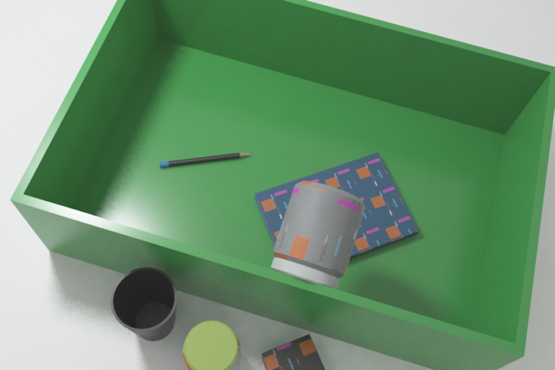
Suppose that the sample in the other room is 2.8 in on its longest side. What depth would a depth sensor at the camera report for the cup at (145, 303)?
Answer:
34 in
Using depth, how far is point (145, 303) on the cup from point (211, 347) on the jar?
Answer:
5.9 in
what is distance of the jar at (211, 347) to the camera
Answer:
29.8 in
